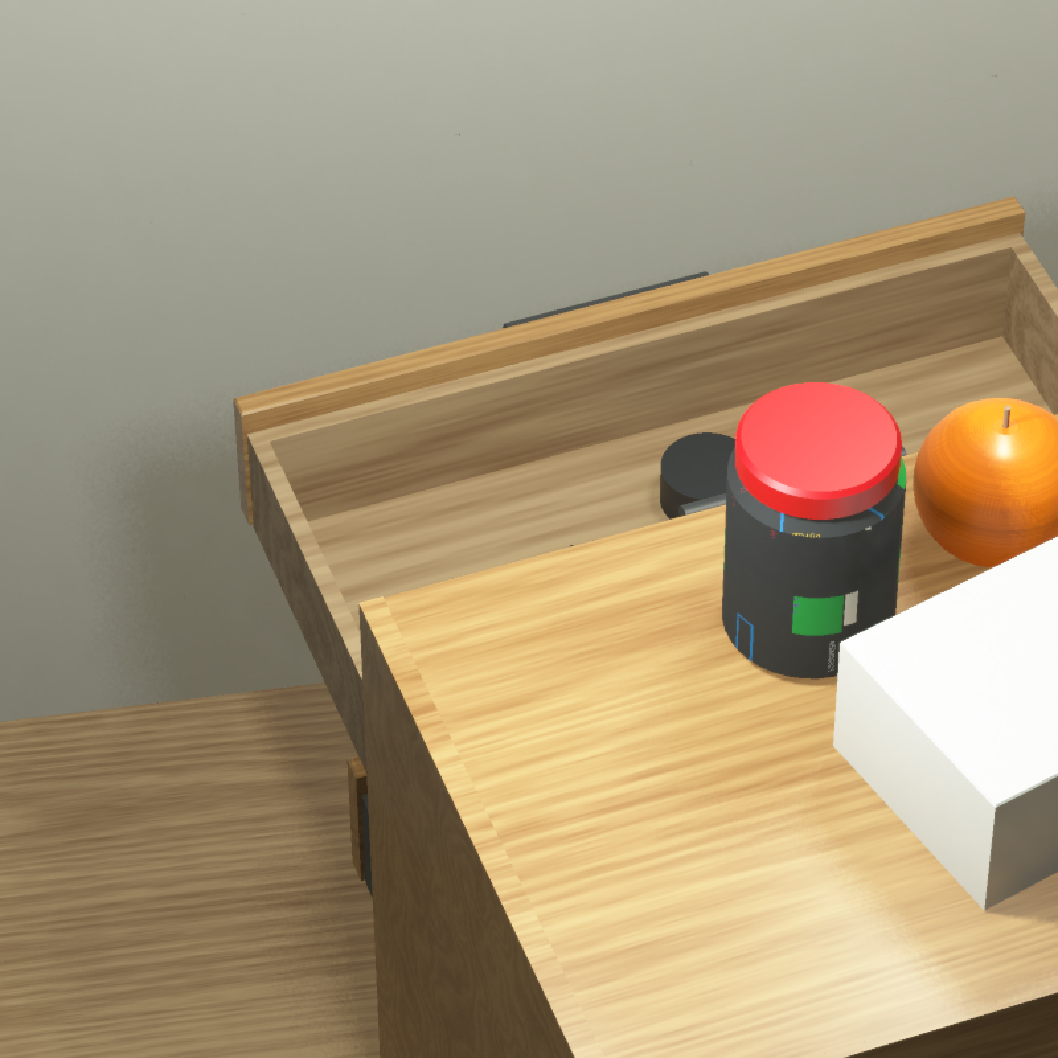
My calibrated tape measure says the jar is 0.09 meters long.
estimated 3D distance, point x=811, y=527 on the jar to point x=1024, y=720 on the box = 0.08 meters.
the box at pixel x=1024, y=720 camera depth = 1.27 meters.
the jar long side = 0.09 meters.
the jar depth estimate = 1.3 meters.
